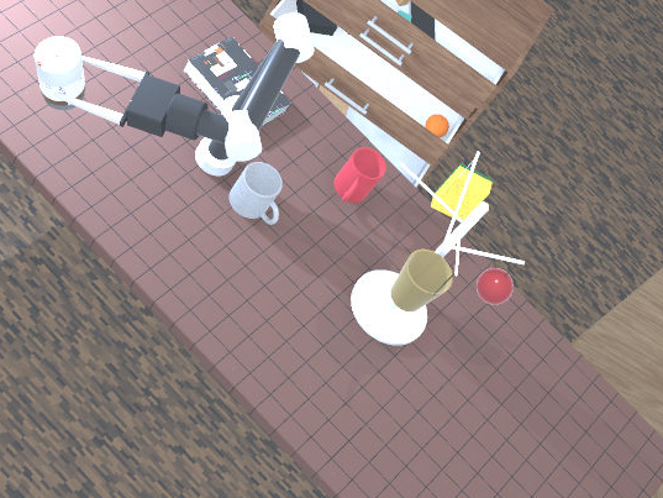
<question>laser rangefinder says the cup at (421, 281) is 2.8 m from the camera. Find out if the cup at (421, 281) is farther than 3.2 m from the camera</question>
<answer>No.</answer>
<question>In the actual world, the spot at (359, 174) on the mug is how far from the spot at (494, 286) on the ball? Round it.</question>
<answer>0.4 m.</answer>
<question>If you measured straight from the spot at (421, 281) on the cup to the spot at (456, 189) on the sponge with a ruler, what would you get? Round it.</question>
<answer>0.2 m.</answer>
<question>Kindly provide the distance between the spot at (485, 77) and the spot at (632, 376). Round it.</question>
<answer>1.1 m.</answer>
